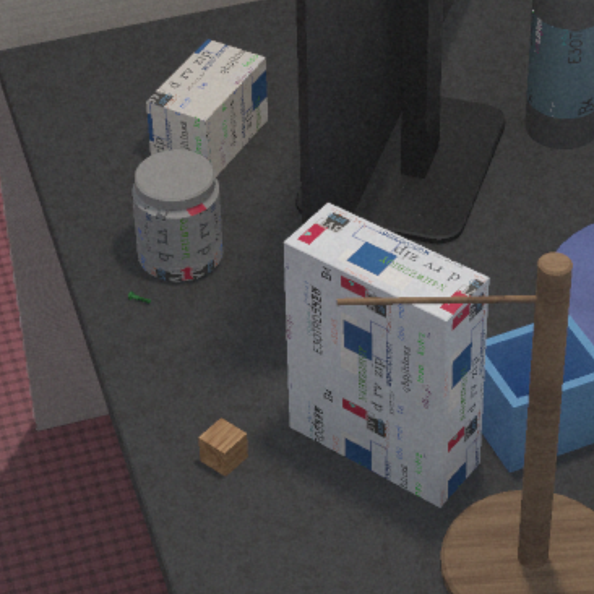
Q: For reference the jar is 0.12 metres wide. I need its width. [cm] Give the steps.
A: Actual size ≈ 12.0 cm (your figure)
Answer: 12.0 cm
